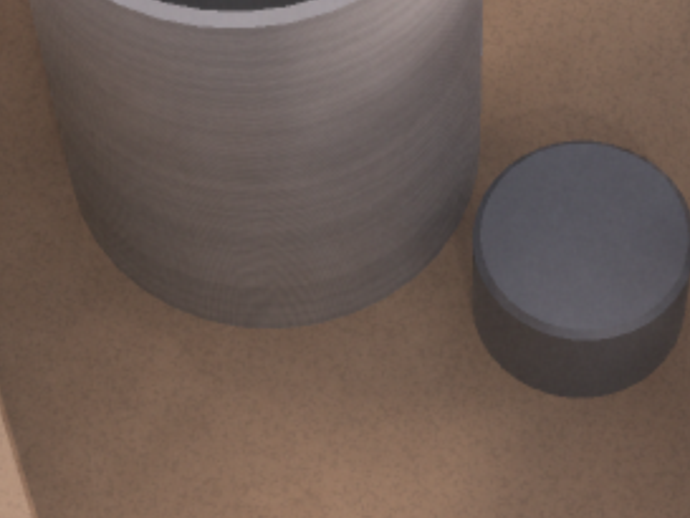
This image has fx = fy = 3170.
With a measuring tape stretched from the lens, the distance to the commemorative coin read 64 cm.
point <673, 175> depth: 61 cm
